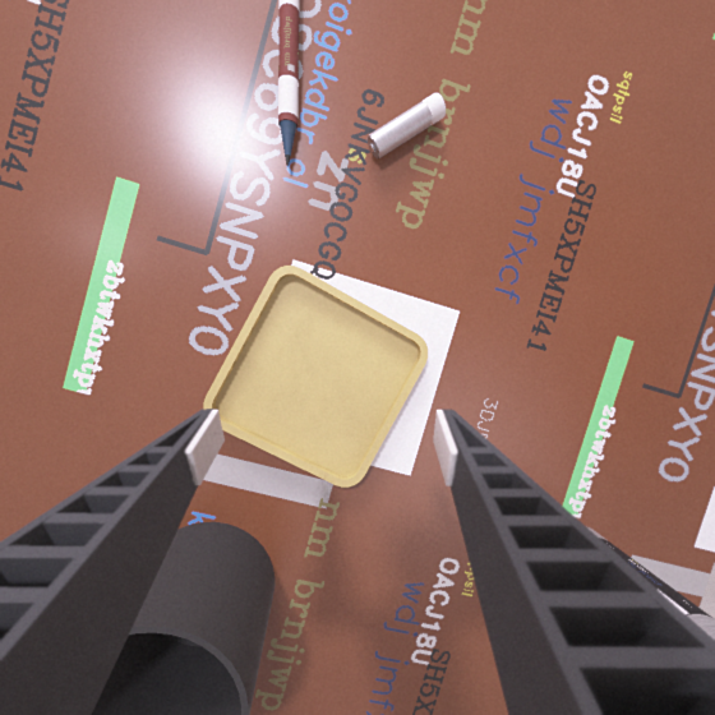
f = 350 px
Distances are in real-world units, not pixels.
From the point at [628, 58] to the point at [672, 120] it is 0.05 m.
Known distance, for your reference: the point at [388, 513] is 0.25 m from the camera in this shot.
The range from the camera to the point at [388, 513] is 0.25 m.
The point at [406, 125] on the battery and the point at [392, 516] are 0.26 m apart.
